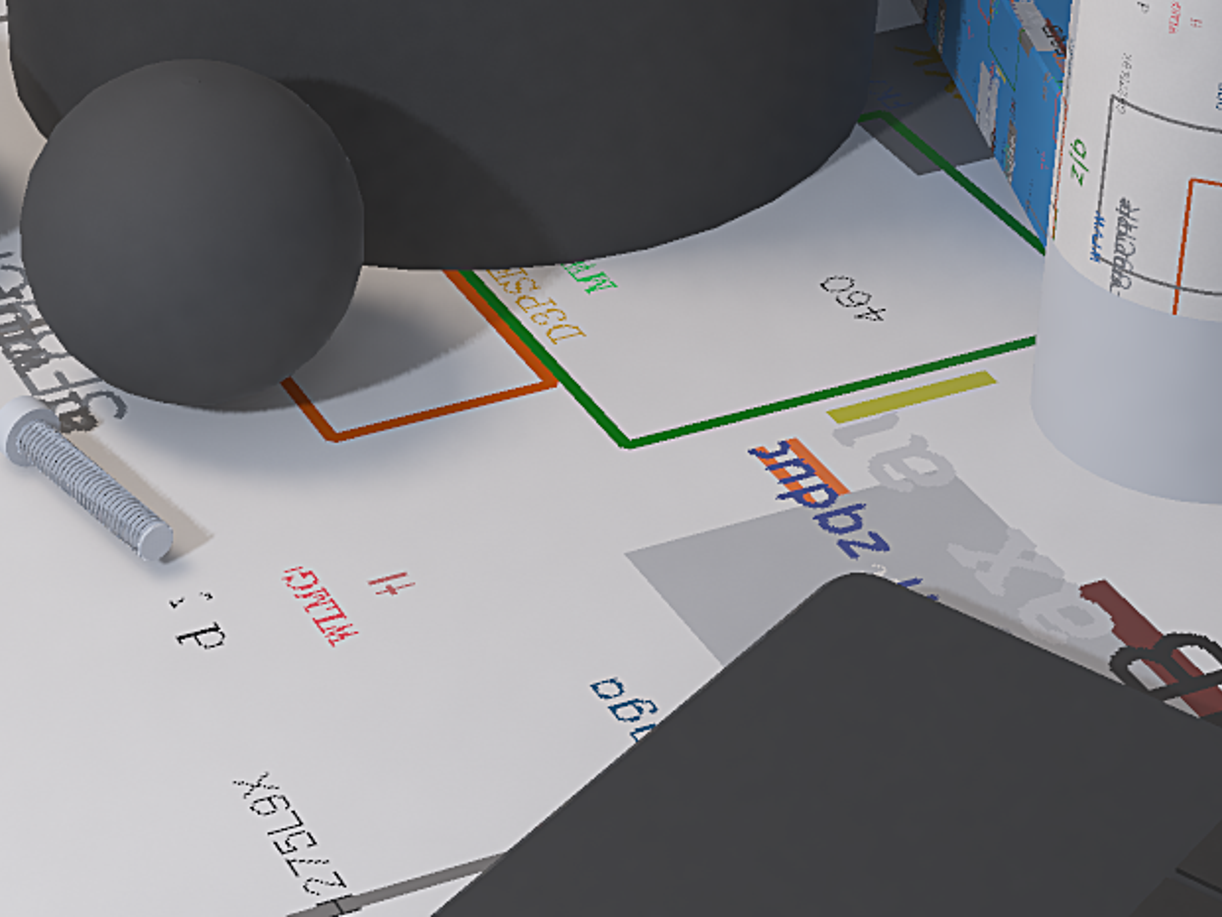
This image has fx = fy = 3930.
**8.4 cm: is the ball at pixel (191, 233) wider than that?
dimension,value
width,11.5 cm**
Yes.

